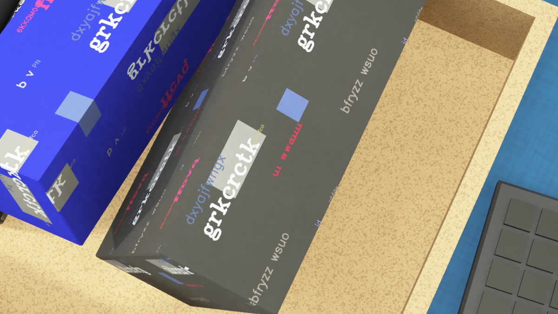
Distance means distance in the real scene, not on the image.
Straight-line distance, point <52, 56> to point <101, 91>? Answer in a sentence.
I'd say 3.6 cm.
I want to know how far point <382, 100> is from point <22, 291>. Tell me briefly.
Estimated: 24.2 cm.
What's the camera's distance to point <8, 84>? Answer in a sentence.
The depth is 63.1 cm.
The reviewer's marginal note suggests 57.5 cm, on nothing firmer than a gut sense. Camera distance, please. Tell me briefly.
63.1 cm from the camera.
